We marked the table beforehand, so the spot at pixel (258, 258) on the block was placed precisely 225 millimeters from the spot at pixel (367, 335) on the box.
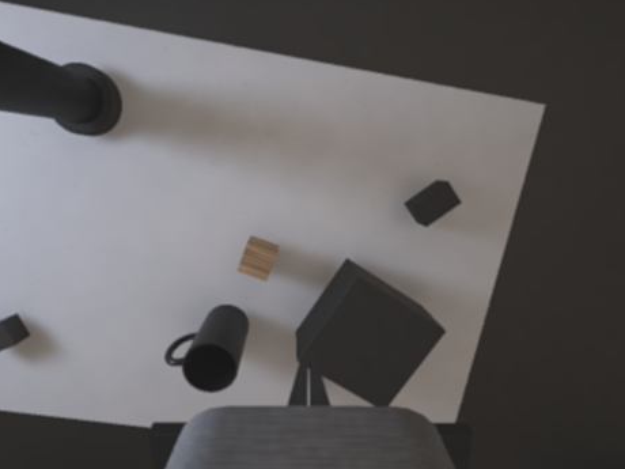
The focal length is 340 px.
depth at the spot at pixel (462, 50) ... 1490 millimeters
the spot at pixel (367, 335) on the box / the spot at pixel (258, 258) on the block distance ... 225 millimeters
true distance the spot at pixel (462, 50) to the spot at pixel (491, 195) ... 1160 millimeters
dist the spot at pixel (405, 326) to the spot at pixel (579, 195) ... 1603 millimeters
